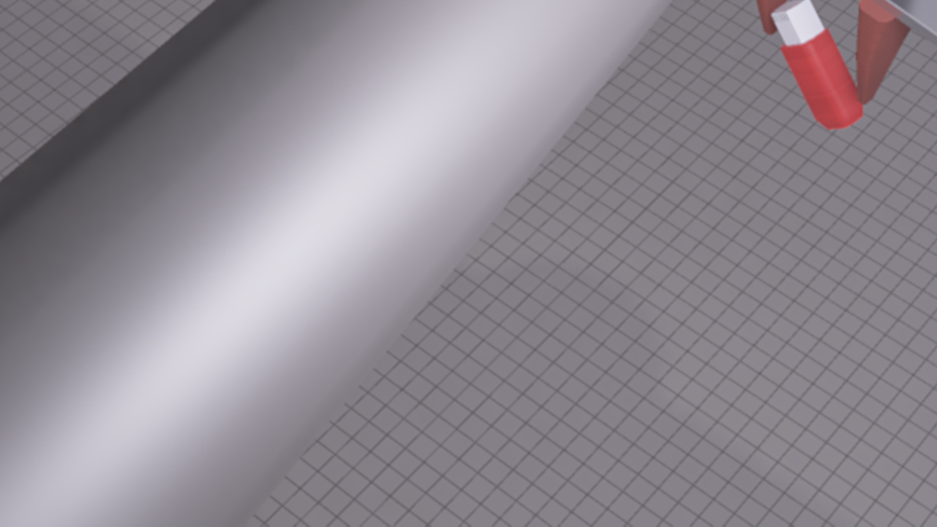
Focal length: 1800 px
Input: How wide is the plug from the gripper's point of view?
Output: 2.2 centimetres.
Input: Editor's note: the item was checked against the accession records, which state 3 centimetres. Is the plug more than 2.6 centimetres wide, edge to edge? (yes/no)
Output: Yes.
